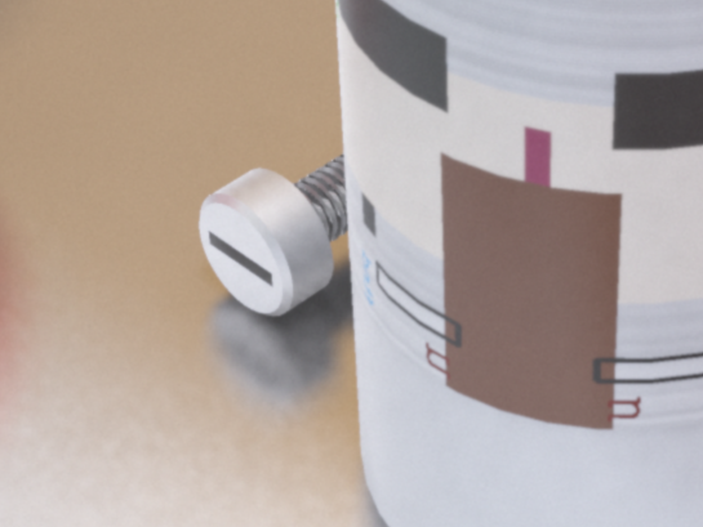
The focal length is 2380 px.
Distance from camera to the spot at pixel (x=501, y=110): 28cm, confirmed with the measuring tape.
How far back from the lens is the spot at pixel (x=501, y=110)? 28cm
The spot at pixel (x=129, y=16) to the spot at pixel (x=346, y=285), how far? approx. 9cm
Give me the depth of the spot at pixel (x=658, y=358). approx. 30.1cm
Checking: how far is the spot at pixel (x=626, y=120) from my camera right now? approx. 27.6cm
